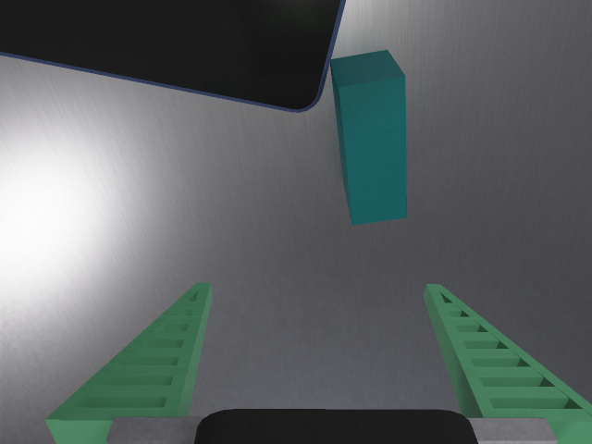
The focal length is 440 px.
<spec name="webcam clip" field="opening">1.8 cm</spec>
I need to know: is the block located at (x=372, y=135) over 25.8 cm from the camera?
Nope
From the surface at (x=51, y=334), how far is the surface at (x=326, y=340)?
15.9 cm
